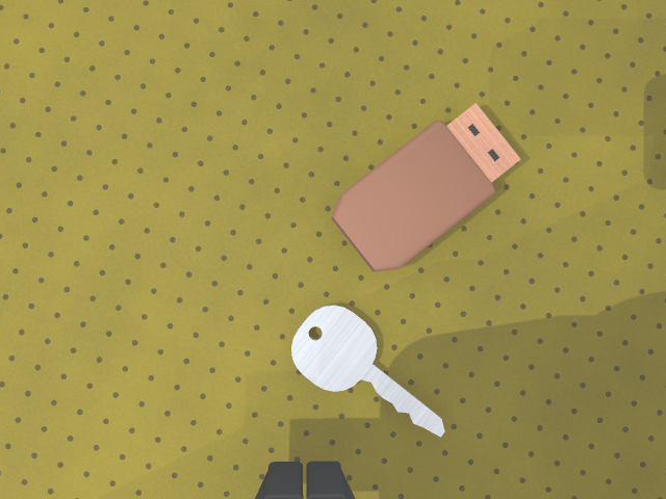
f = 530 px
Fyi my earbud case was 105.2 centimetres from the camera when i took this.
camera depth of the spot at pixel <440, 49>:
16.4 centimetres
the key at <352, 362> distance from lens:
15.5 centimetres
